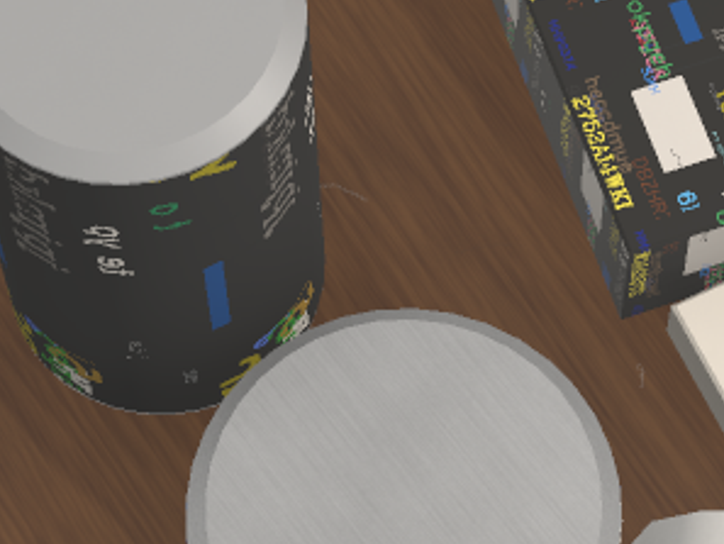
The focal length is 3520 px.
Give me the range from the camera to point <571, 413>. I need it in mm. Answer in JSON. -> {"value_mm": 690}
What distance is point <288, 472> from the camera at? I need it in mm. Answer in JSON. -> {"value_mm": 686}
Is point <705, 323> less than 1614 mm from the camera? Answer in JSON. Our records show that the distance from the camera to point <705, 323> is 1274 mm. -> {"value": true}
